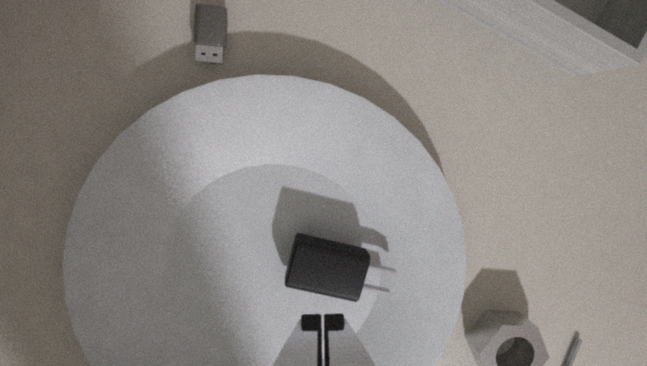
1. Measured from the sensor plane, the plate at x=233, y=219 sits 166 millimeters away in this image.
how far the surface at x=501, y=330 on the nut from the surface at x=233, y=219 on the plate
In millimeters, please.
128 millimeters
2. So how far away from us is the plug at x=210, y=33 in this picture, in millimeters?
151 millimeters
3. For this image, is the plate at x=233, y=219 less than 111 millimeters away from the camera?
no
